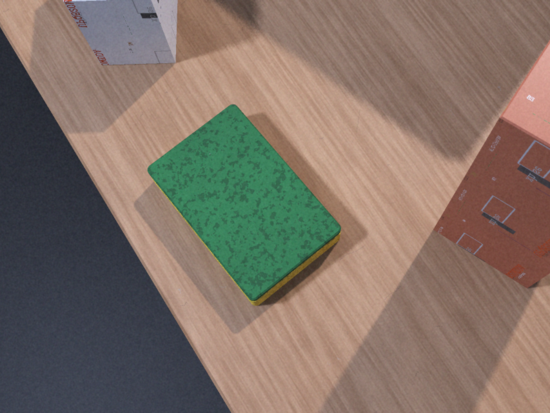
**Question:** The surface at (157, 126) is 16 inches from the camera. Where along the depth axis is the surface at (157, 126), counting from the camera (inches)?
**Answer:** The answer is 16 inches.

